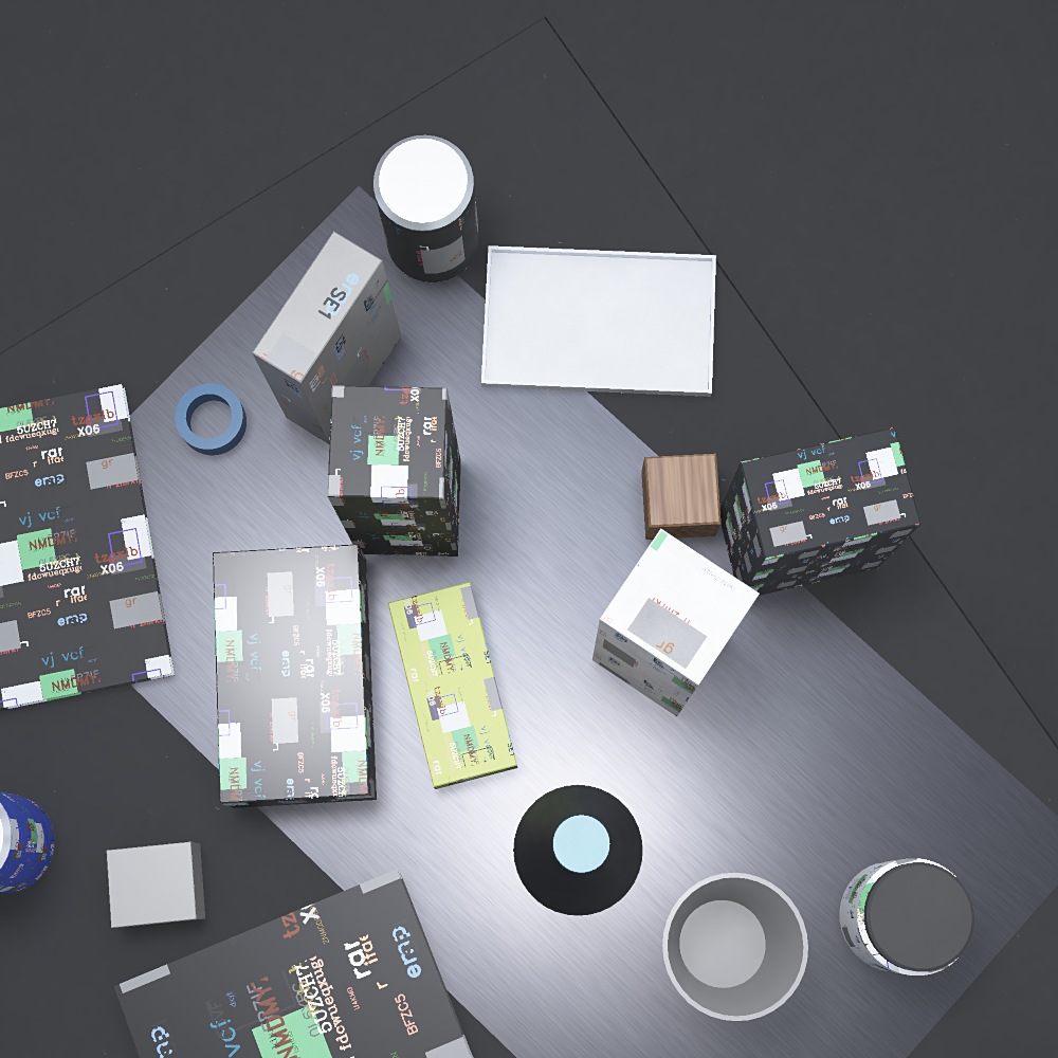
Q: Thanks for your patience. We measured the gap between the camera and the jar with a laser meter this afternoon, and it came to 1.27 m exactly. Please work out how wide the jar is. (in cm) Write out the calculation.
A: Distance from the camera = 127.0 cm (your figure)
Endpoints: (906, 859), (906, 973)
Apparent size = 973 - 859 = 114 px
Focal length ≈ 2040 px
Physical size = distance from the camera · apparent size / focal length = 127.0 · 114 / 2040 = 7.1 cm
